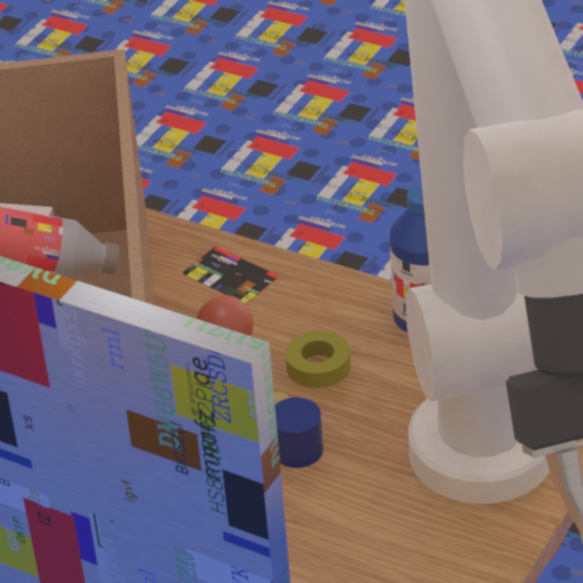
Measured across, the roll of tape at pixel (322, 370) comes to 0.06 metres.
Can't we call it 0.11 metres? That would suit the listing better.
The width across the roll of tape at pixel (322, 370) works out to 0.06 metres.
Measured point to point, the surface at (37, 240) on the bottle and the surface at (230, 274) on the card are 0.23 metres apart.
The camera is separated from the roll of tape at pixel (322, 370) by 2.03 metres.
